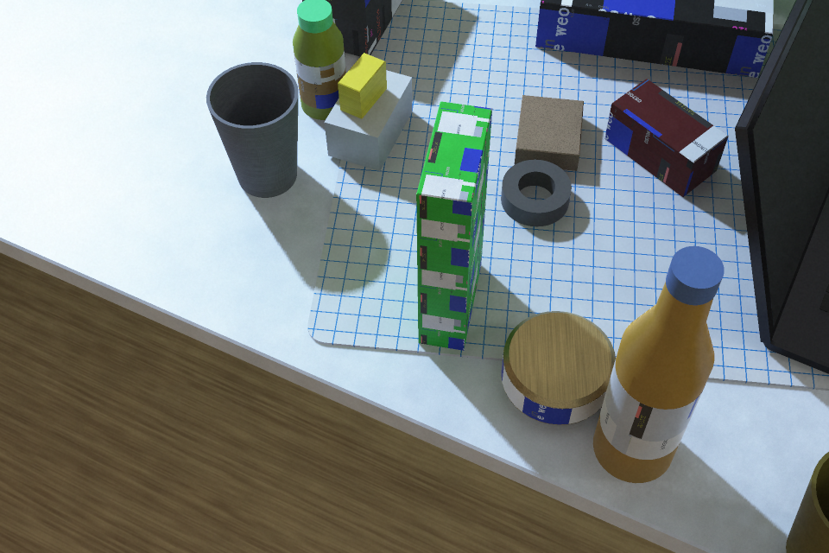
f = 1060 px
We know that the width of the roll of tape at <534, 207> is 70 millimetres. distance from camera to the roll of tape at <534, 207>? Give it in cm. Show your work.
Real size = 7.0 cm (from the question)
Endpoints: (502, 193), (570, 193)
Size in pixels = 570 − 502 = 68 px
Distance from the camera = focal length × real size / size in pixels = 1060 × 7.0 / 68 = 109.1 cm
